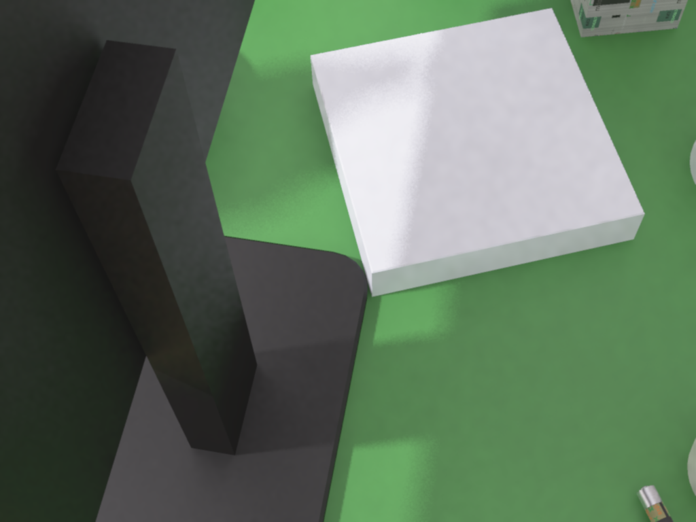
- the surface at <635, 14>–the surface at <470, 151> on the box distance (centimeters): 17.3
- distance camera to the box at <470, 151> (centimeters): 62.4
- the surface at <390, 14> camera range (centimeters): 72.2
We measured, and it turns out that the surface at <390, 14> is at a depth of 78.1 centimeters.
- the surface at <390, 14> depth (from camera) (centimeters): 78.1
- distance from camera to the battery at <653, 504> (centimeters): 57.7
